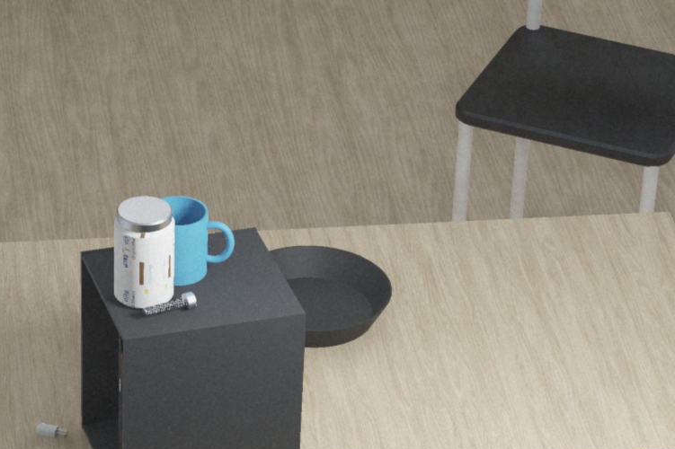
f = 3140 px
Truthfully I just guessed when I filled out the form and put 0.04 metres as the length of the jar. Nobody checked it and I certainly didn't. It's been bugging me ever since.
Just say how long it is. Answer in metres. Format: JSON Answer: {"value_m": 0.15}
